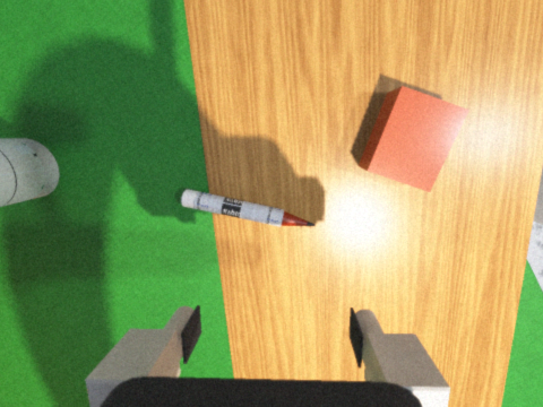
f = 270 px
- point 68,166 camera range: 26.9 centimetres
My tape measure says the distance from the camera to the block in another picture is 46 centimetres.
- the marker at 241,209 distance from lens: 24.4 centimetres
